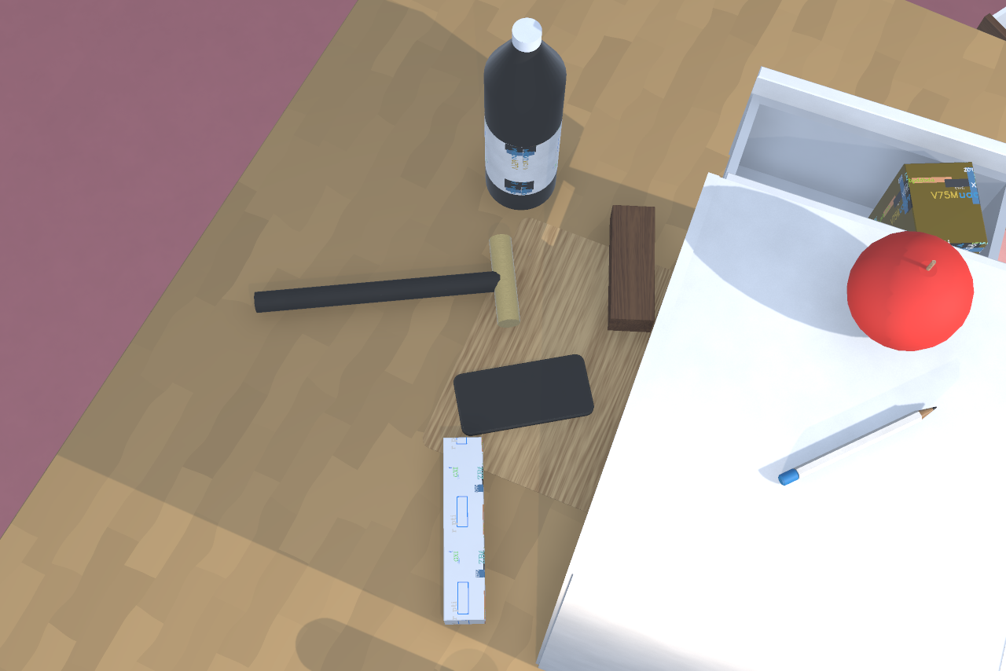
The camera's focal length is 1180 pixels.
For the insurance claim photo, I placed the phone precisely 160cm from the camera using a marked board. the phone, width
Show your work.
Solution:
Depth: about 160.0 cm (given)
Edges: (518, 364), (529, 425)
Size in pixels = sqrt((529 - 518)^2 + (425 - 364)^2) = 62 px
Physical size = depth * size in pixels / focal length = 160.0 * 62 / 1180 = 8.4 cm
